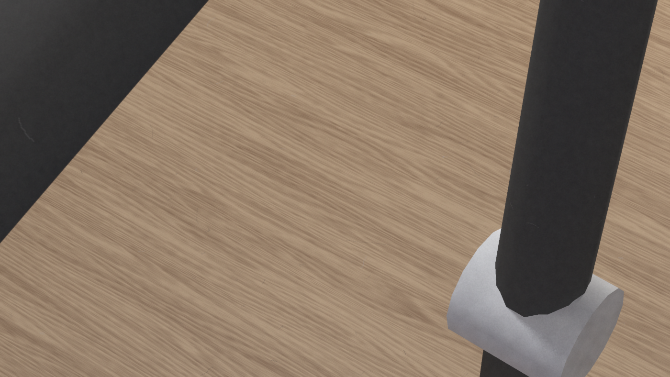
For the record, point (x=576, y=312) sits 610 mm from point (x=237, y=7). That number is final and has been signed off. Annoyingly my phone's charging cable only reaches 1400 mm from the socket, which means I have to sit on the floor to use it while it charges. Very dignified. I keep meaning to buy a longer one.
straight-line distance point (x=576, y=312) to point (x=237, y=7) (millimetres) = 610
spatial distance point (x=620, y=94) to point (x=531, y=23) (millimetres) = 618
